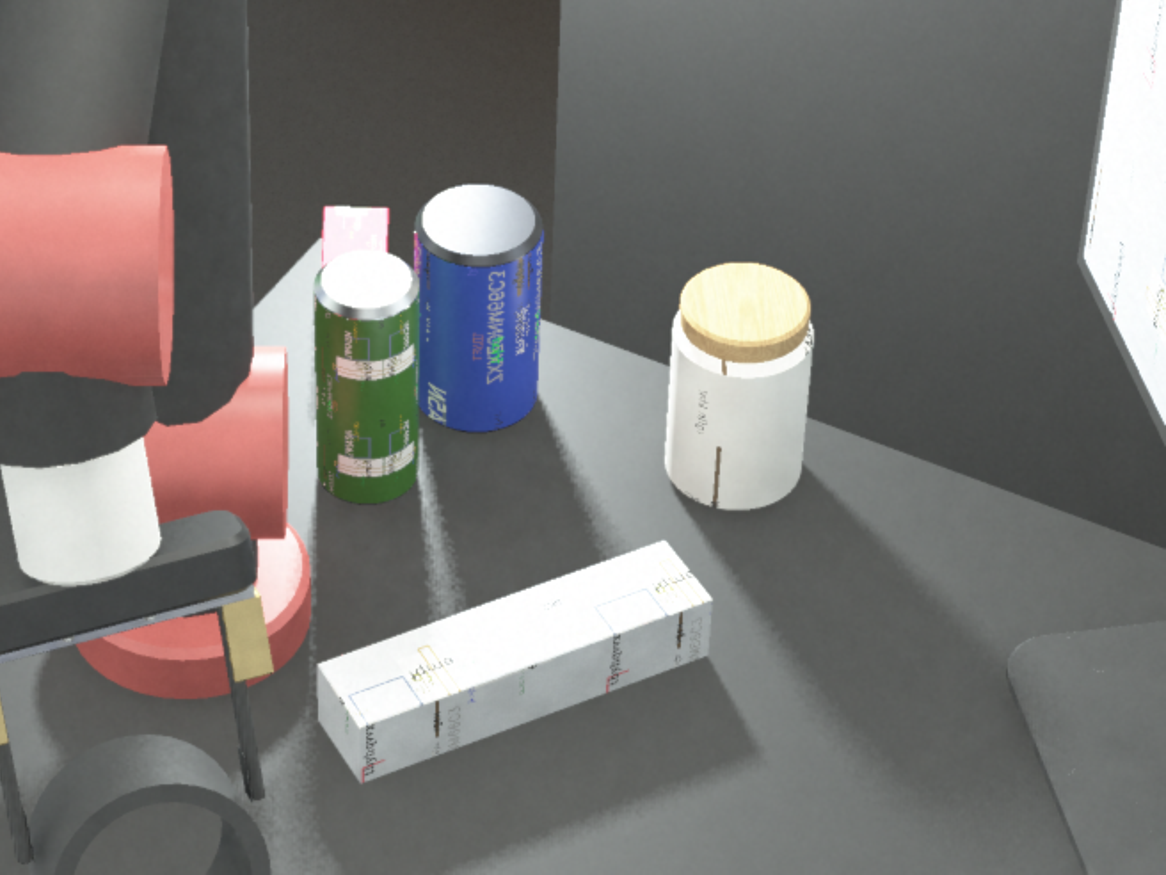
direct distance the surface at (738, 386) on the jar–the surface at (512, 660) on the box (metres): 0.19
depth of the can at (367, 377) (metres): 1.88
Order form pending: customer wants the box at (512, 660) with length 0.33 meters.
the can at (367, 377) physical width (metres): 0.05
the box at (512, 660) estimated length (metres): 0.2
